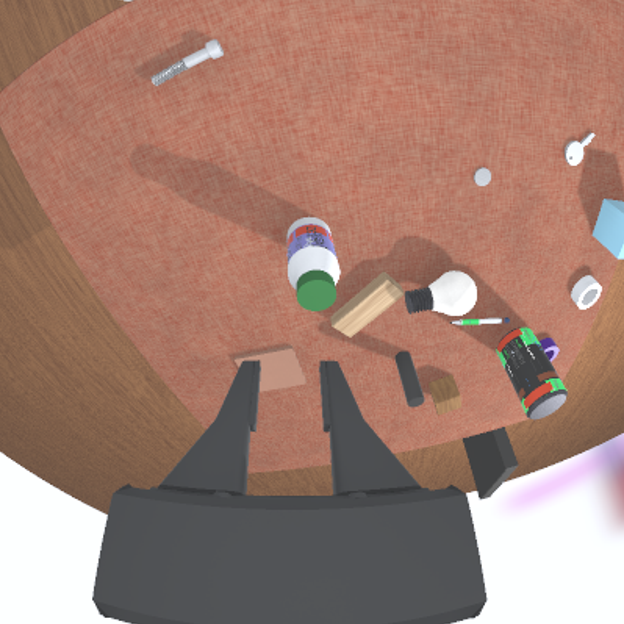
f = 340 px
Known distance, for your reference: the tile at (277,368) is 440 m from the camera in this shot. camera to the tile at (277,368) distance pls About 440 millimetres, going by the photo. Is 440 m a typo?
